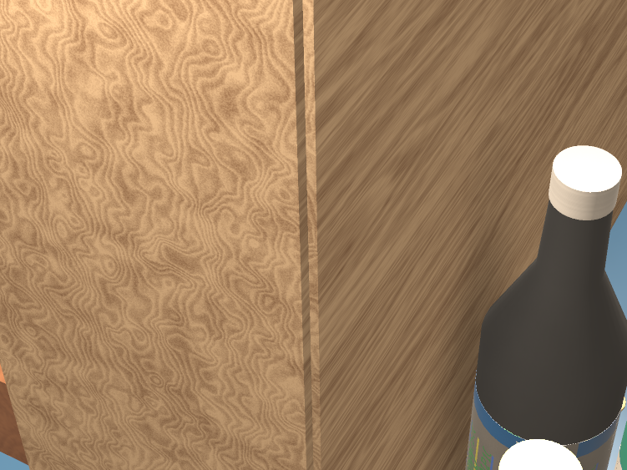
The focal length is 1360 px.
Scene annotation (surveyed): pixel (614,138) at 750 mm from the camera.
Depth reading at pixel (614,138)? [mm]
750 mm
